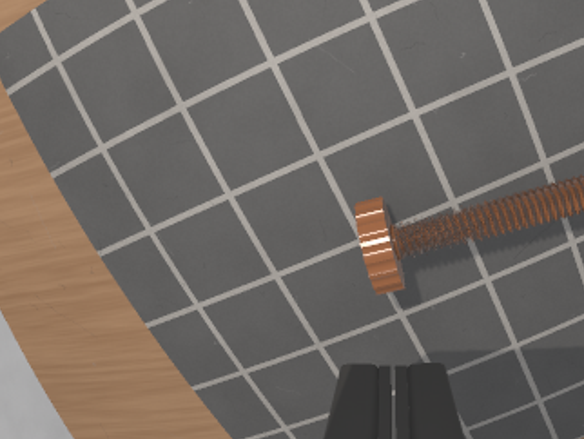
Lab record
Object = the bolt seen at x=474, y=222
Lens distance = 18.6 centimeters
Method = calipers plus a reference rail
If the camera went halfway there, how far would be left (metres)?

That would be 0.093m.

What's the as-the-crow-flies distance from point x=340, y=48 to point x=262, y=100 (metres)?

As the crow flies, point x=340, y=48 to point x=262, y=100 is 0.031m.

